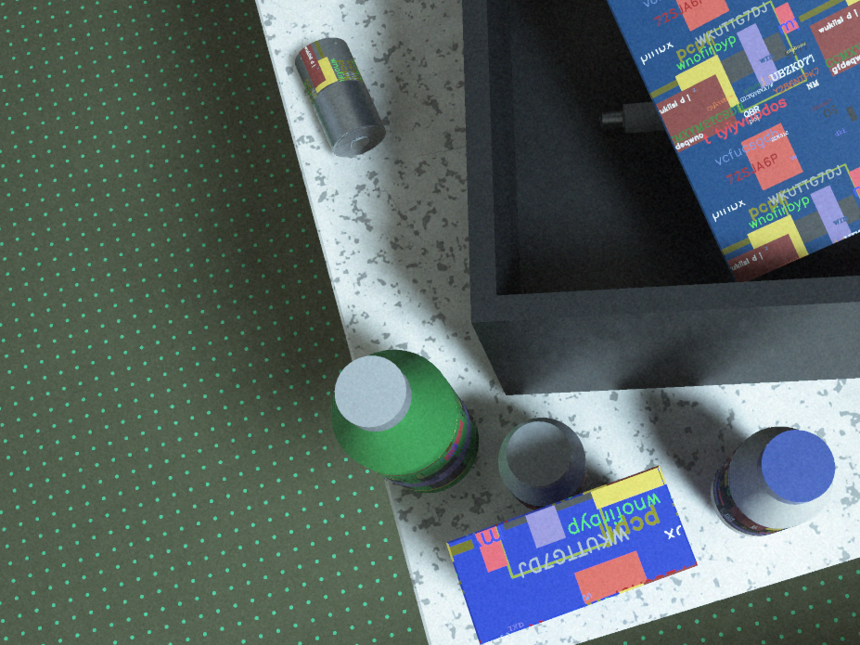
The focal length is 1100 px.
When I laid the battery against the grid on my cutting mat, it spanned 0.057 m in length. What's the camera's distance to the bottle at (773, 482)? 0.379 m
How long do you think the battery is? 0.057 m
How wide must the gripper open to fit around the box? 0.033 m
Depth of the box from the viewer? 0.349 m
